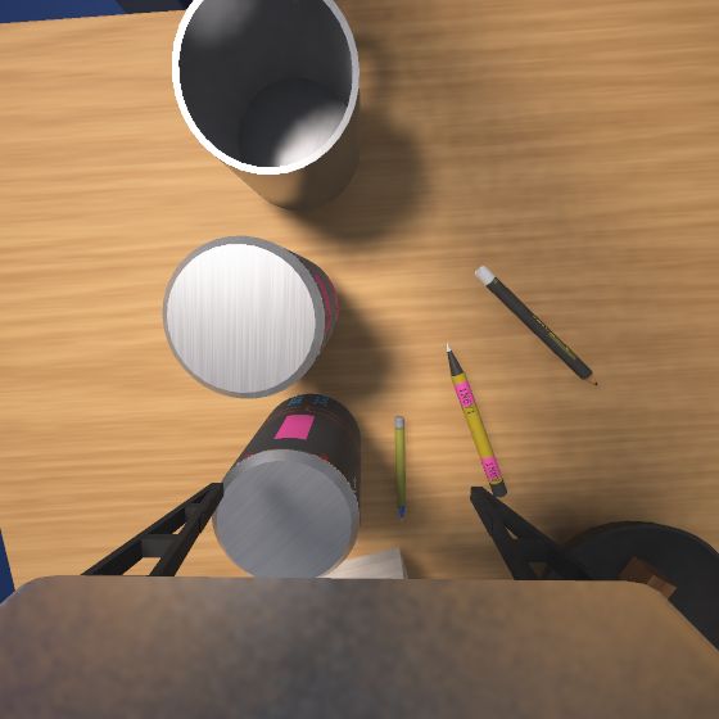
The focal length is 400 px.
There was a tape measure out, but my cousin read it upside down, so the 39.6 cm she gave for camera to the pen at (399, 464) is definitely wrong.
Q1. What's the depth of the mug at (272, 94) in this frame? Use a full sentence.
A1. In camera coordinates, the mug at (272, 94) has a depth of 25.7 cm.

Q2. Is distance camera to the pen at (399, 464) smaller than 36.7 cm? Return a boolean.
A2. True

